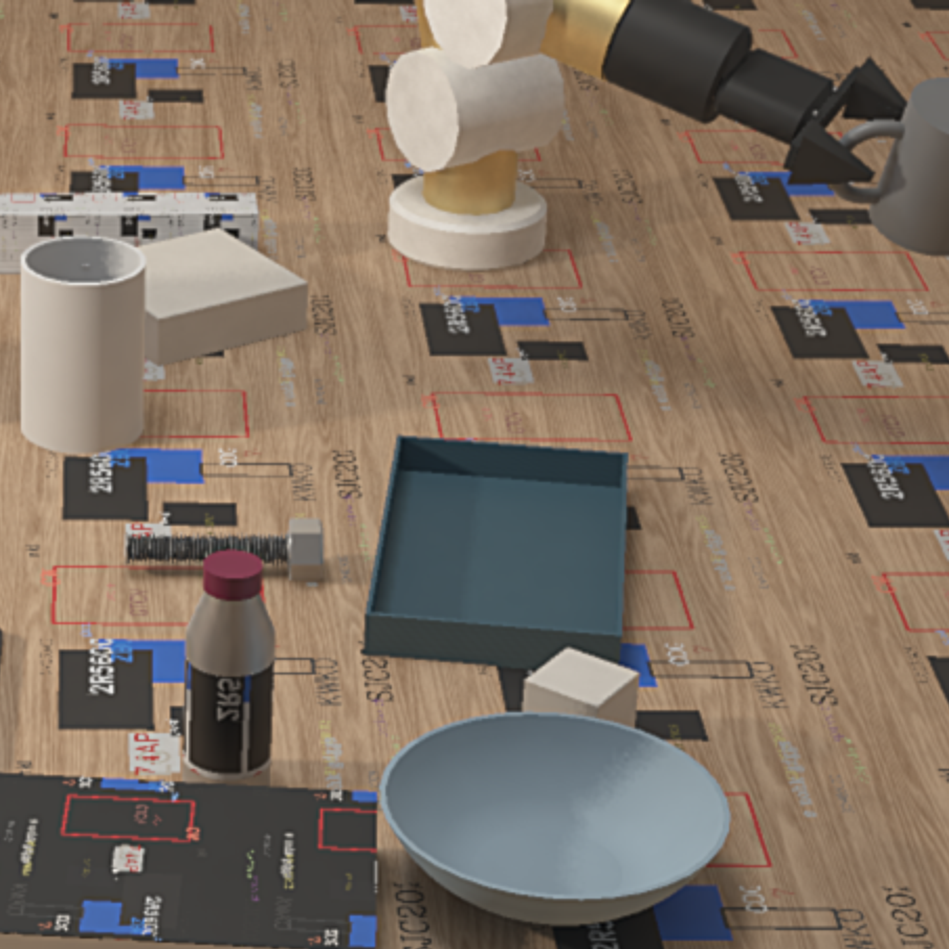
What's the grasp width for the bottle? 0.04 m
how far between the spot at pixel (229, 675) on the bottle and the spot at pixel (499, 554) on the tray 0.33 m
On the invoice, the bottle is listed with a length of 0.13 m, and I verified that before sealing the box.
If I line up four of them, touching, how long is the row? 0.52 m
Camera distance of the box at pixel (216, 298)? 2.34 m
